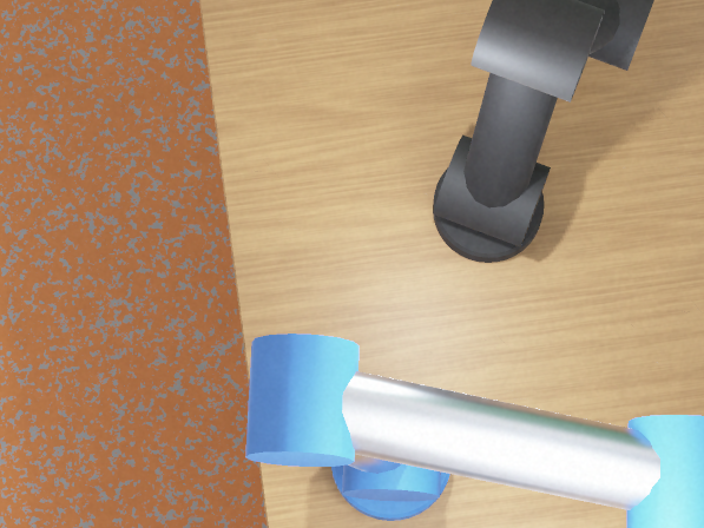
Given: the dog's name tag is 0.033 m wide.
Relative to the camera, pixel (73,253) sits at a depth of 3.5 m.
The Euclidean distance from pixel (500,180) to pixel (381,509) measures 0.4 m.
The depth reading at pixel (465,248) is 2.7 m.
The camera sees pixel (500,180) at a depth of 2.6 m.
